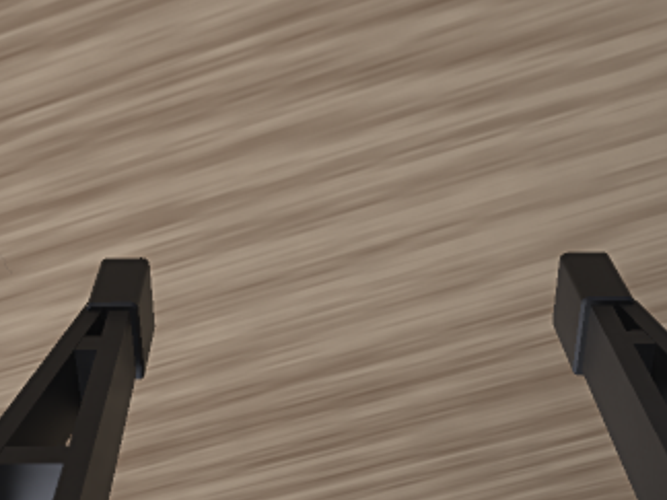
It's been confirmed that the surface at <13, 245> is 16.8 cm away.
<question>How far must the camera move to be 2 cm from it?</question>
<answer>14.8 cm</answer>
